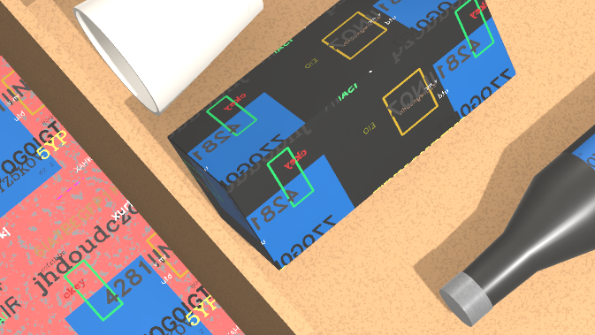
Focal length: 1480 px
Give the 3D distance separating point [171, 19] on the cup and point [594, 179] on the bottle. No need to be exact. As the crow flies, point [171, 19] on the cup to point [594, 179] on the bottle is 28 centimeters.
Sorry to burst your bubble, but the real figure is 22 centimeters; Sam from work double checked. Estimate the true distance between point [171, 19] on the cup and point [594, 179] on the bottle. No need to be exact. The 3D distance between point [171, 19] on the cup and point [594, 179] on the bottle comes to 22 centimeters.
